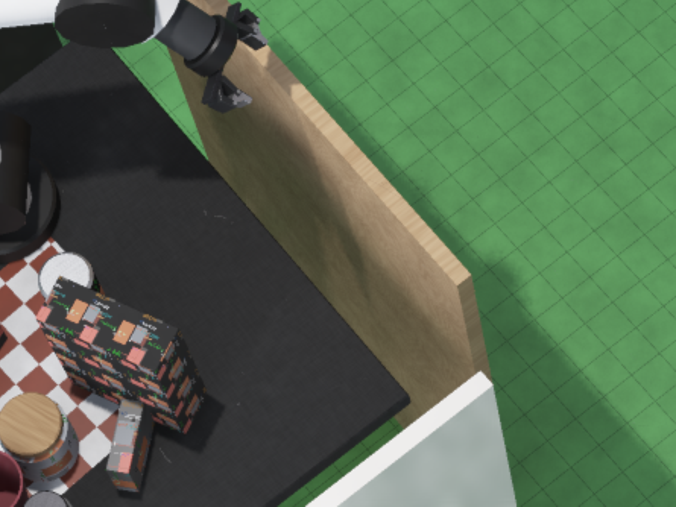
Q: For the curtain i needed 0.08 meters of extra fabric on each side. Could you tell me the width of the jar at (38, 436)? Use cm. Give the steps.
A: Distance from the camera ≈ 351.2 cm
Edge pixels: (10, 454), (66, 417)
Apparent size = √((66 − 10)² + (454 − 417)²) = 67 px
Focal length ≈ 3060 px
Physical size = distance from the camera × apparent size ÷ focal length = 351.2 × 67 ÷ 3060 = 7.7 cm
